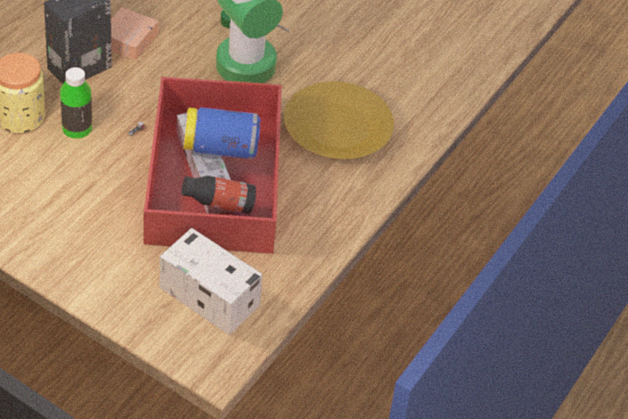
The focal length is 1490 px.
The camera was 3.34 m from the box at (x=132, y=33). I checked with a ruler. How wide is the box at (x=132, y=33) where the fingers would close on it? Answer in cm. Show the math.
Depth = 334.0 cm (given)
Endpoints: (112, 27), (151, 42)
Apparent size = sqrt((151 - 112)^2 + (42 - 27)^2) = 42 px
Real size = depth * apparent size / focal length = 334.0 * 42 / 1490 = 9.4 cm
